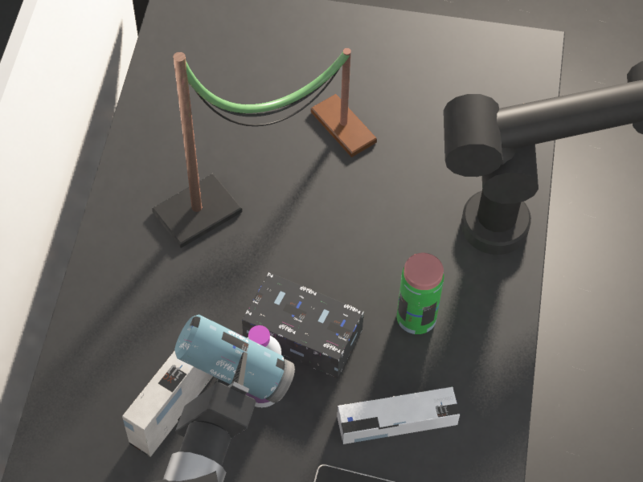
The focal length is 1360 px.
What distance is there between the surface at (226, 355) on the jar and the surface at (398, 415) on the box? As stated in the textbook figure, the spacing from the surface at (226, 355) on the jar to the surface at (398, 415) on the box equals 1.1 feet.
It's 1.1 feet.

